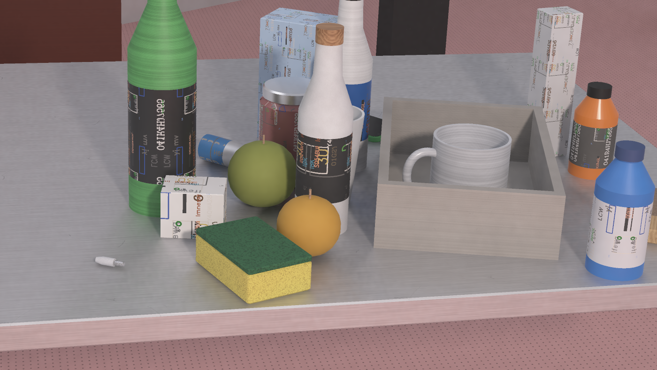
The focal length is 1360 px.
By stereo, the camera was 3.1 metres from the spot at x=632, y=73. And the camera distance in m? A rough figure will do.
3.1 metres
